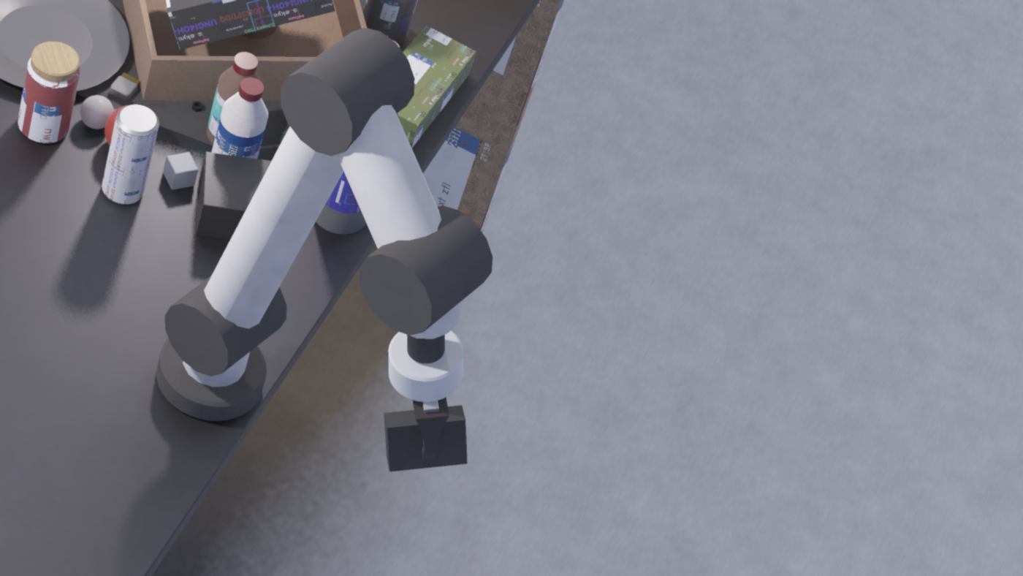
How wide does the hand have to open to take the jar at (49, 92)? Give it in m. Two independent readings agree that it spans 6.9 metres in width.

6.9 metres can't be right. It looks like about 0.06 metres.

